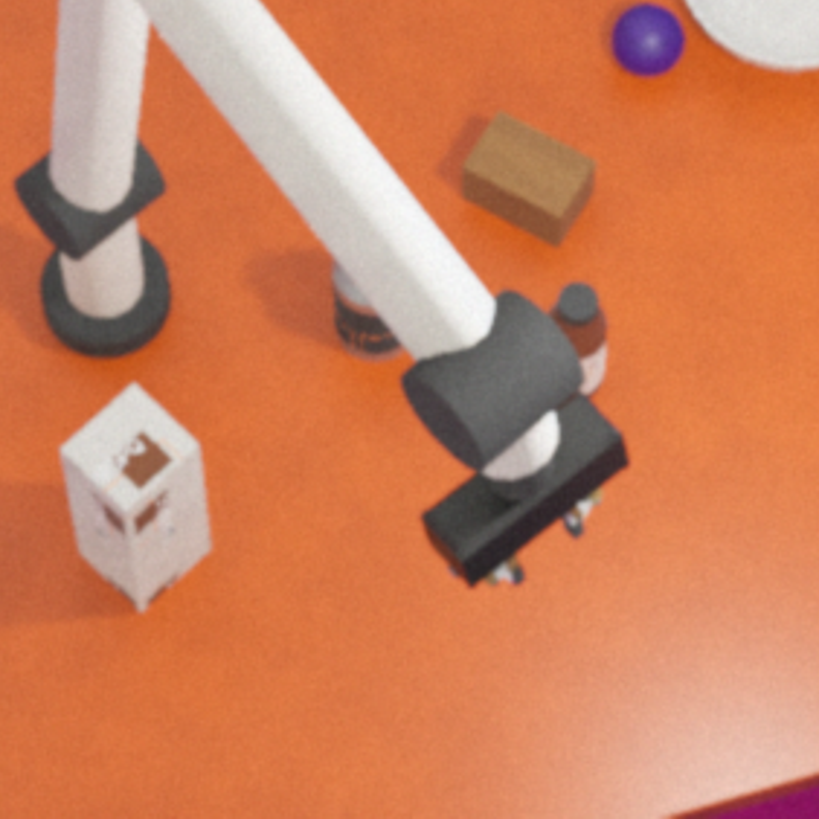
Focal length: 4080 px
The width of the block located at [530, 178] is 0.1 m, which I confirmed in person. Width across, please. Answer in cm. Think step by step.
Actual size = 10.0 cm (your figure)
Answer: 10.0 cm
